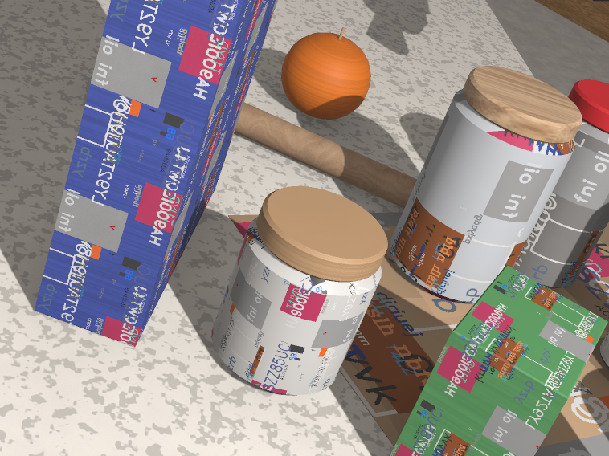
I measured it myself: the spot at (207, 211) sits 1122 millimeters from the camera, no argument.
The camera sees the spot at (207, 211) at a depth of 1122 millimeters.
